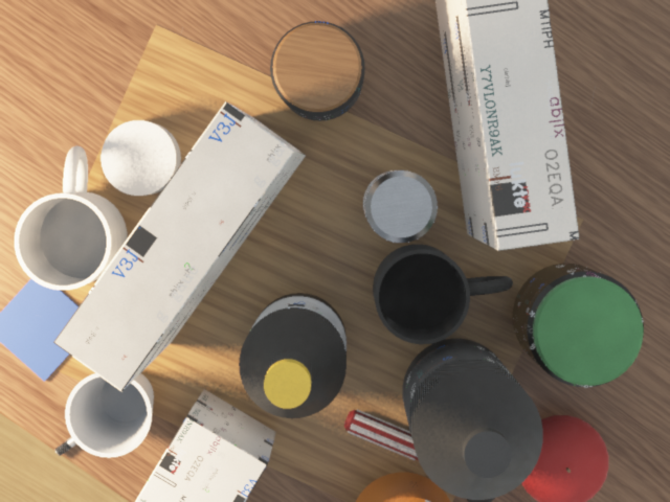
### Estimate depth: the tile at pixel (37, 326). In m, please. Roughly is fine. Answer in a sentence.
The distance between the lens and the tile at pixel (37, 326) is 1.4 metres.

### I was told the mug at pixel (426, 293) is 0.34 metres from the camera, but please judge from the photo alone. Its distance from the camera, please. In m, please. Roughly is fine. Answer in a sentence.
The z-distance from the camera to the mug at pixel (426, 293) is 1.4 metres.

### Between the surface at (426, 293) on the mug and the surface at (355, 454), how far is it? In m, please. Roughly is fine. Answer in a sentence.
Going straight from the surface at (426, 293) on the mug to the surface at (355, 454) covers 0.14 metres.

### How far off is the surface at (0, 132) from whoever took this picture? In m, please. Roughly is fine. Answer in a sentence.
In camera coordinates, the surface at (0, 132) has a depth of 1.4 metres.

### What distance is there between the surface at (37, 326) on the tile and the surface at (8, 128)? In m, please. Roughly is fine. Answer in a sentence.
The 3D distance between the surface at (37, 326) on the tile and the surface at (8, 128) comes to 0.16 metres.

